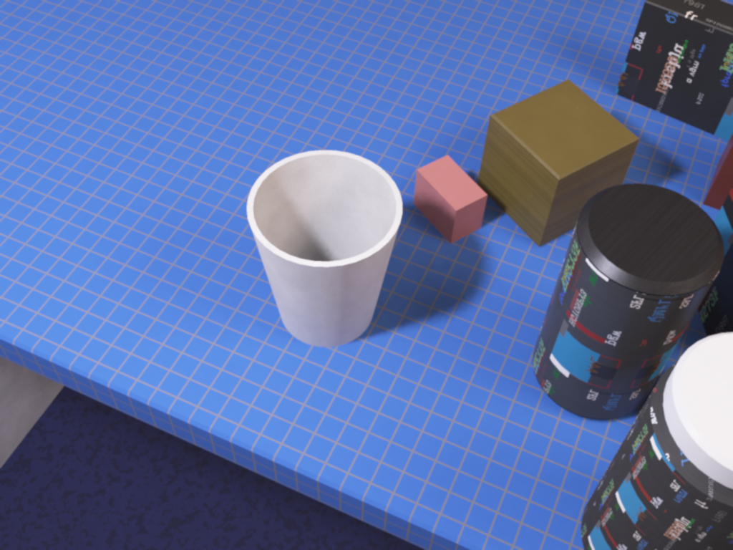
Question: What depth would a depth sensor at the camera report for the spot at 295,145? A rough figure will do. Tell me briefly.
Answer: 0.59 m from the camera.

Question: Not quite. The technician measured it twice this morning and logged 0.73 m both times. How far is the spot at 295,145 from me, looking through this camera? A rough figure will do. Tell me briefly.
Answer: It's 0.73 m, as stated.

